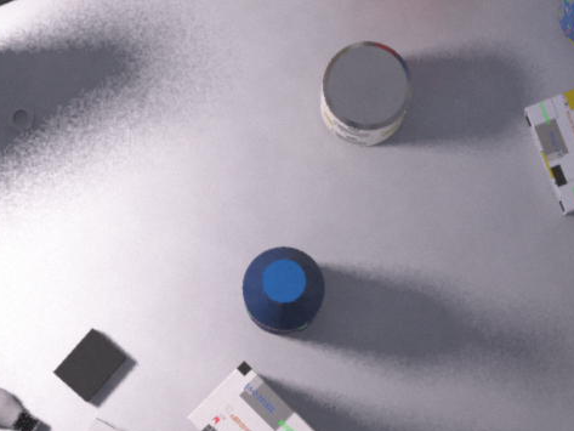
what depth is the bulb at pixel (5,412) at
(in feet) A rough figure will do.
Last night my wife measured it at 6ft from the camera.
6ft
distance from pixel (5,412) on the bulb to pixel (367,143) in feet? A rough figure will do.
roughly 1ft
